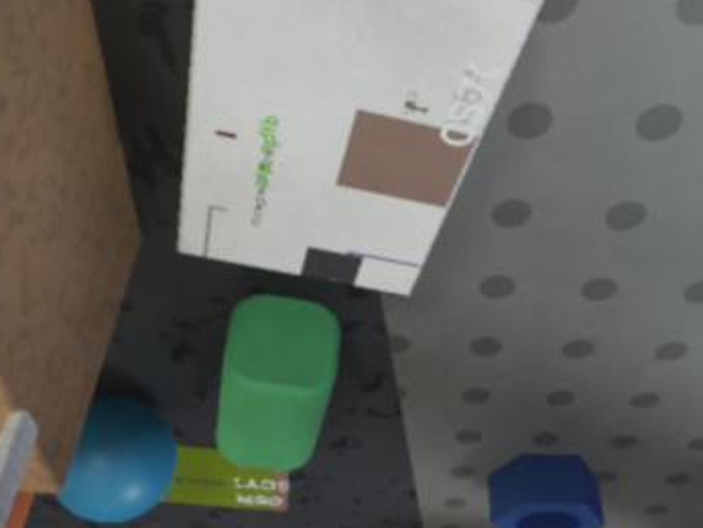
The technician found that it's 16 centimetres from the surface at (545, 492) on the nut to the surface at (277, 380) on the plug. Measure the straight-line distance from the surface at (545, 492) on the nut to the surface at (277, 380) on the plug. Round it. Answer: 16 centimetres
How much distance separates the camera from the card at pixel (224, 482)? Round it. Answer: 39 centimetres
